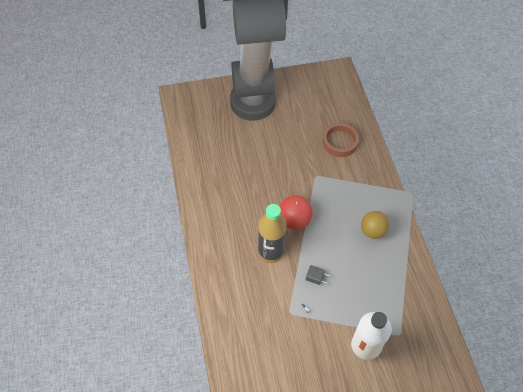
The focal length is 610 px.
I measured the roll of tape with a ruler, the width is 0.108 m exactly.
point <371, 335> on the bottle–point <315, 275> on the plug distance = 0.259 m
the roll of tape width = 0.108 m
